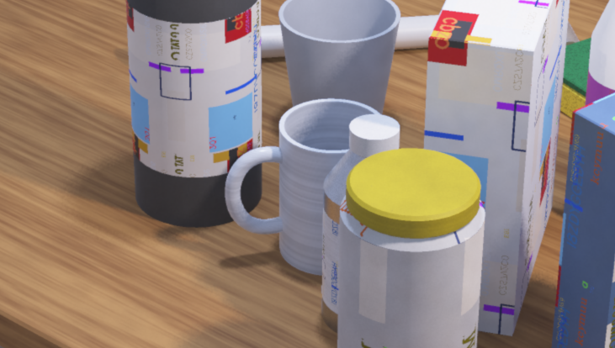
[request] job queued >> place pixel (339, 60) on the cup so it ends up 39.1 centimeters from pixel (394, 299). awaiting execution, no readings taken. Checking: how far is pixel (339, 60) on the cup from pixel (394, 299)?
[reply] 30.4 centimeters.
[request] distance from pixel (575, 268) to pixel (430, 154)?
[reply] 10.7 centimeters.
